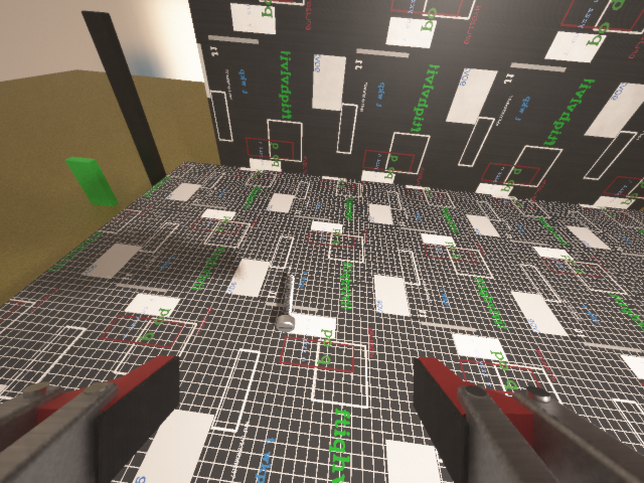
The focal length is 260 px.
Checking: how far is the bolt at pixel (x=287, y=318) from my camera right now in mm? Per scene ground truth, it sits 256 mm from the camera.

256 mm.

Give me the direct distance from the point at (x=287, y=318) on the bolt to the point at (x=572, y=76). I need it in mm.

752 mm.

